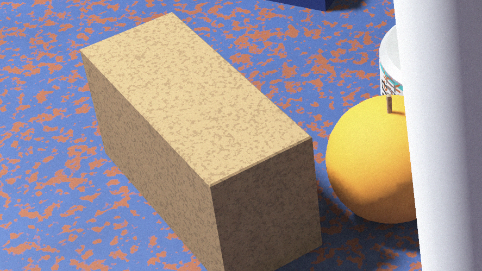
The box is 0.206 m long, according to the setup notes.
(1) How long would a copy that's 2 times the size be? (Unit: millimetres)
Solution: 412 mm
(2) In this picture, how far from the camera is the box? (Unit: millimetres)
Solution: Approx. 713 mm
